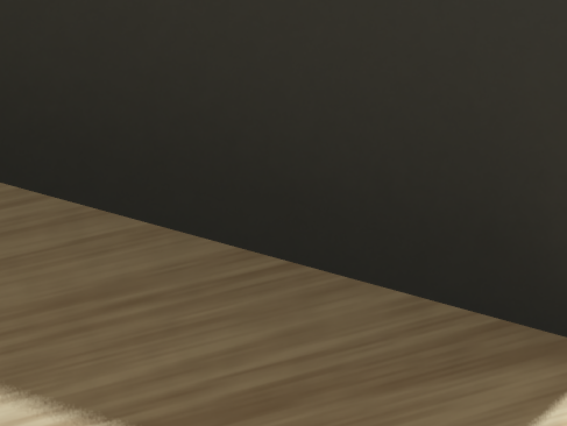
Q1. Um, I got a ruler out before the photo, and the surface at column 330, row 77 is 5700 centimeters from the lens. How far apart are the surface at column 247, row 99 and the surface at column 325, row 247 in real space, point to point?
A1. 4.9 centimeters

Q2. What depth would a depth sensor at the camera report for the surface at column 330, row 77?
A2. About 42.8 centimeters, going by the photo. Is 5700 centimeters a typo?

